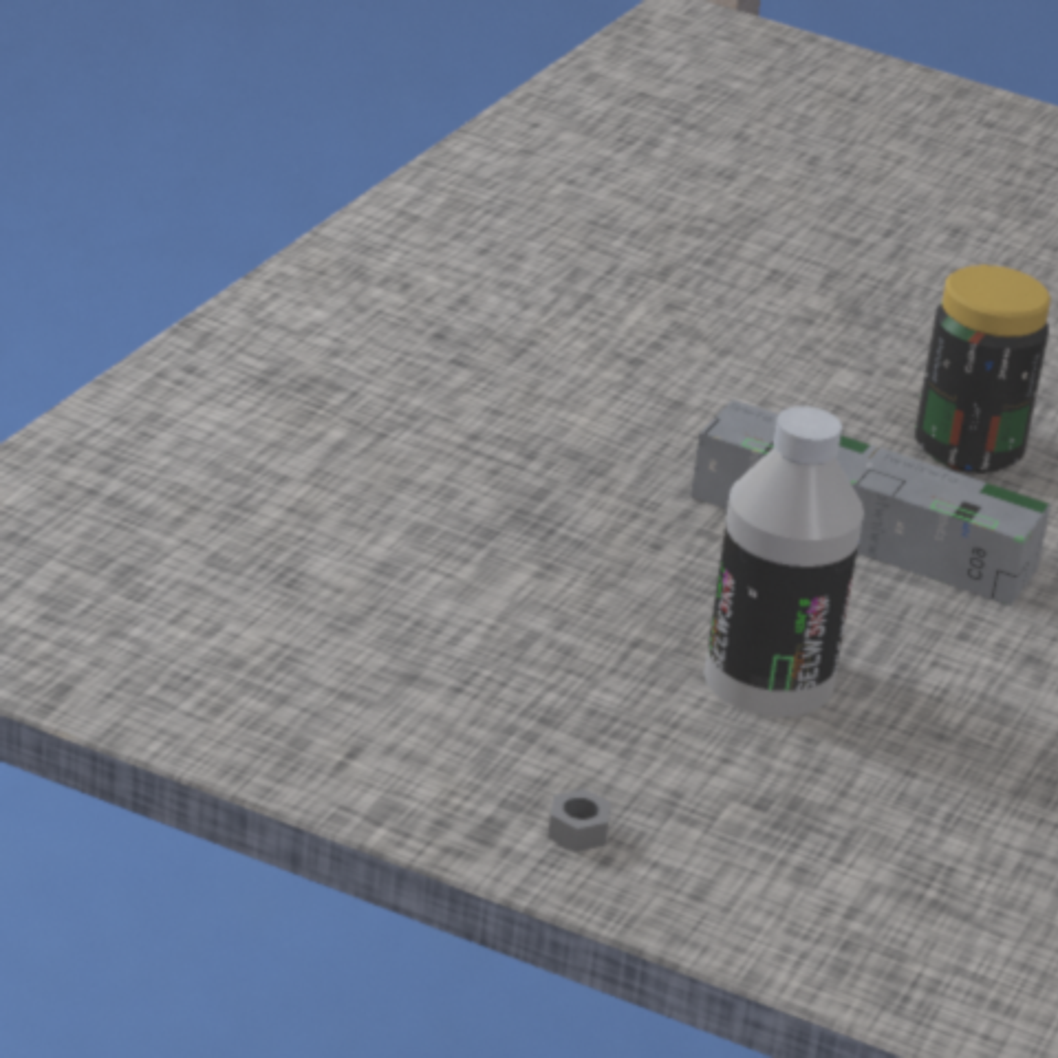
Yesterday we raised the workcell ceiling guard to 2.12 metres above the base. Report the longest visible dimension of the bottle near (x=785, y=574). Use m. 0.15 metres.
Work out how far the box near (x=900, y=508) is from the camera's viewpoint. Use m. 1.59 metres.
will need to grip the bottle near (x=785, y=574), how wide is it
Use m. 0.06 metres.
